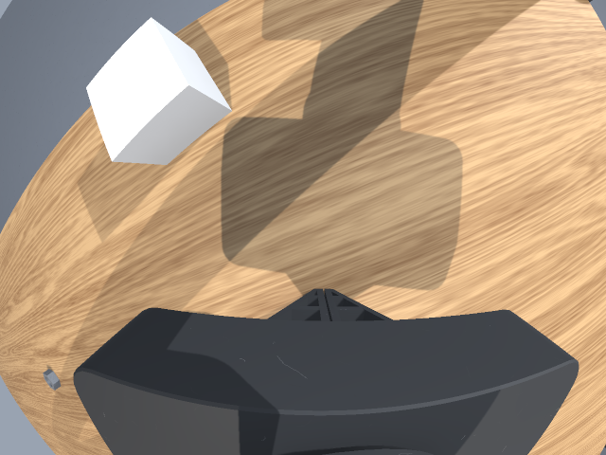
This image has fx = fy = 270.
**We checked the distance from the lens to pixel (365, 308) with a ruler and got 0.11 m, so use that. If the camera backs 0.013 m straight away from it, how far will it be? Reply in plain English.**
That would be 0.123 m.

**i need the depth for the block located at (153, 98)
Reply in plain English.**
Depth: 0.096 m.

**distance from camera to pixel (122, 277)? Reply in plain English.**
Depth: 0.168 m.

